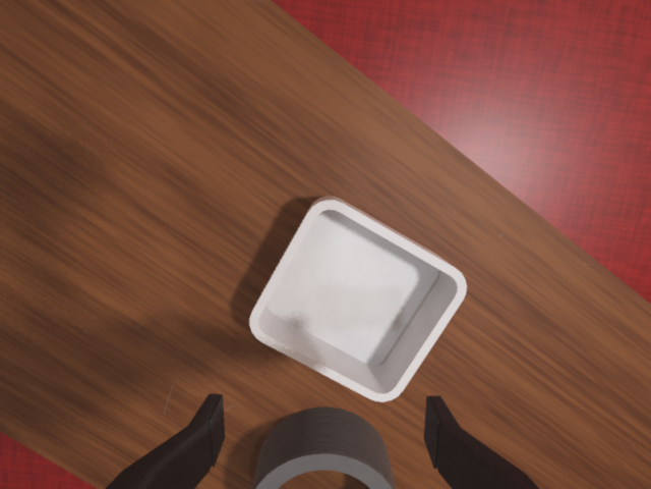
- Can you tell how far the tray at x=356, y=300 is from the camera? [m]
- Its depth is about 0.266 meters.
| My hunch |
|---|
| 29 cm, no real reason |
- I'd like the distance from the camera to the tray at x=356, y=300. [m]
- I'd say 0.266 meters.
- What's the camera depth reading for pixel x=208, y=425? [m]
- I'd say 0.136 meters.
